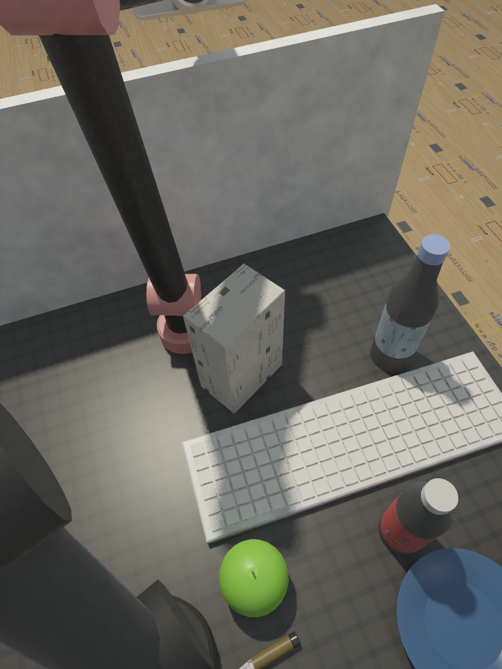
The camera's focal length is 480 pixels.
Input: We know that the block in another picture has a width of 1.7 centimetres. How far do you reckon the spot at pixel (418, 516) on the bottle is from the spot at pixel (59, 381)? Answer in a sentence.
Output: Going straight from the spot at pixel (418, 516) on the bottle to the spot at pixel (59, 381) covers 51.4 centimetres.
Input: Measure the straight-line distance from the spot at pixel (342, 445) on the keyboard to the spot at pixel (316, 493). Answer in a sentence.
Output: A straight line from the spot at pixel (342, 445) on the keyboard to the spot at pixel (316, 493) would be 7.2 centimetres long.
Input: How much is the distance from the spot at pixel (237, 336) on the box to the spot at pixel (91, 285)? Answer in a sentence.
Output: The direct distance between the spot at pixel (237, 336) on the box and the spot at pixel (91, 285) works out to 34.4 centimetres.
